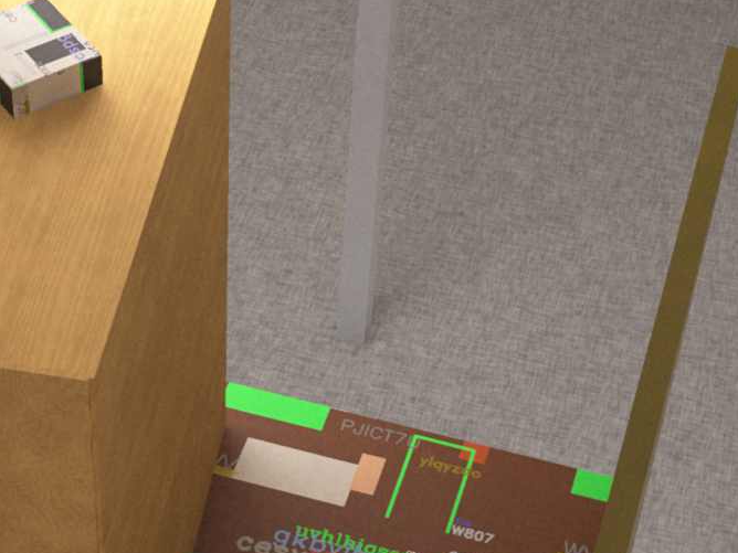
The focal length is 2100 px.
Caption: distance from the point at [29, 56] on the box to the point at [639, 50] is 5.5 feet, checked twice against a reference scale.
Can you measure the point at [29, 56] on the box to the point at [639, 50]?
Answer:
5.5 feet
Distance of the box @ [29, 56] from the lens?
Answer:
3.6 feet
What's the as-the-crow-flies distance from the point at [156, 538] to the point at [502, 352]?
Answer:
3.6 feet
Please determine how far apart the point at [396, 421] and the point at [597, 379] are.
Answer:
0.8 feet
